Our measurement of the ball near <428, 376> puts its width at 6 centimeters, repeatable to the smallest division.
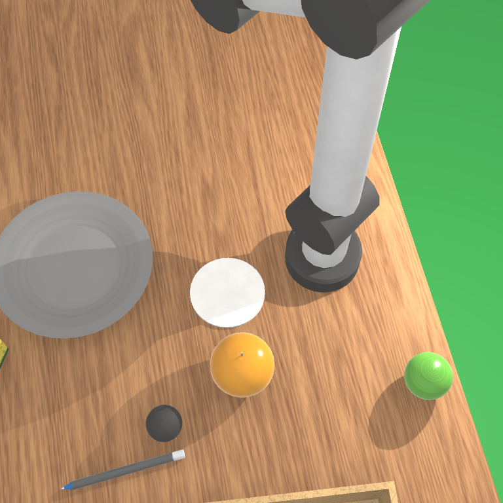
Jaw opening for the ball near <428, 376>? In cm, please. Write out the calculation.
Real size: about 6.0 cm (given)
There's nothing to calculate: the width is 6.0 cm.
